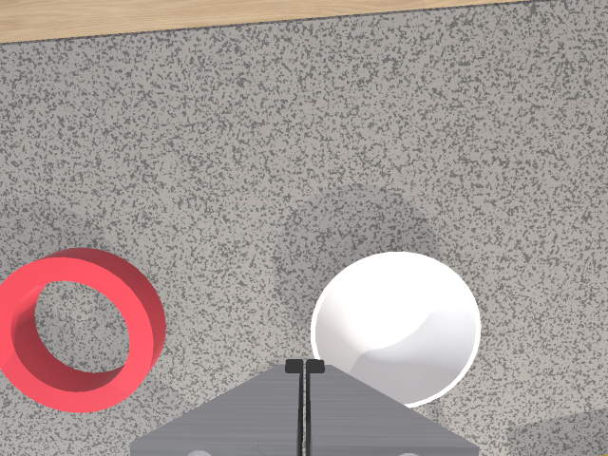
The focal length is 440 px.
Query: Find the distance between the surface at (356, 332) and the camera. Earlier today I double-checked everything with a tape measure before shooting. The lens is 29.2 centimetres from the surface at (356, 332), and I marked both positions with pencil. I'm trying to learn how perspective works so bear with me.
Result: 29.2 centimetres.
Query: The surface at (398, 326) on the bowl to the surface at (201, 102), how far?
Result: 19.2 centimetres.
